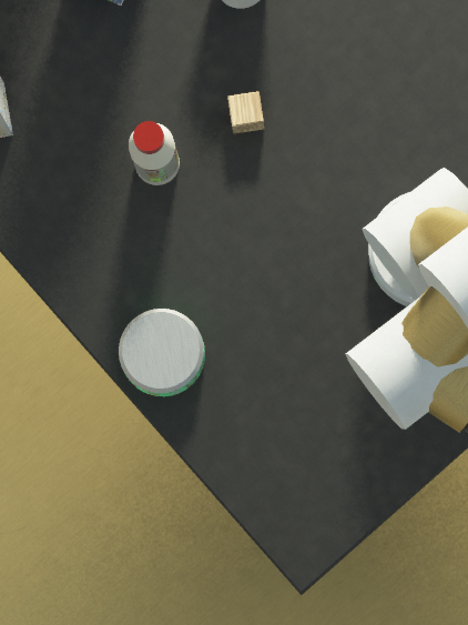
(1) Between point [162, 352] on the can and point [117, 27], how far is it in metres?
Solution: 0.35 meters.
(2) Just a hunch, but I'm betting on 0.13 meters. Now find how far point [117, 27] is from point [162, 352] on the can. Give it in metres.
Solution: 0.35 meters.
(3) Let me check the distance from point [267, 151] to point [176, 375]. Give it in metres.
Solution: 0.25 meters.
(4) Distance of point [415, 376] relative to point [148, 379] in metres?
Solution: 0.31 meters.
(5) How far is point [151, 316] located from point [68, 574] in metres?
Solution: 0.94 meters.
